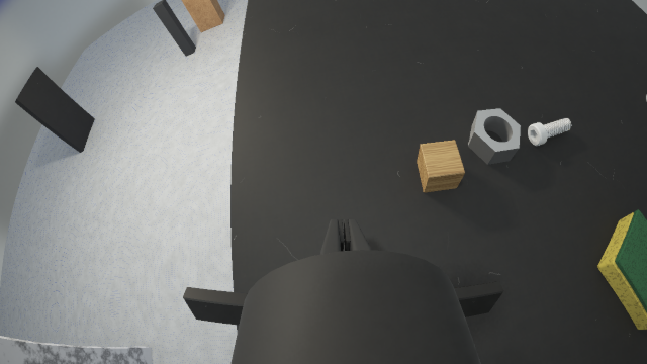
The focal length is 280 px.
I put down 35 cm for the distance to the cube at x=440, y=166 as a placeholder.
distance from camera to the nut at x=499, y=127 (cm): 19.3
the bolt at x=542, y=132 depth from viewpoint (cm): 17.3
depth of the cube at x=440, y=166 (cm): 17.2
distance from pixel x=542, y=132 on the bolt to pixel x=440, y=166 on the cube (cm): 10.6
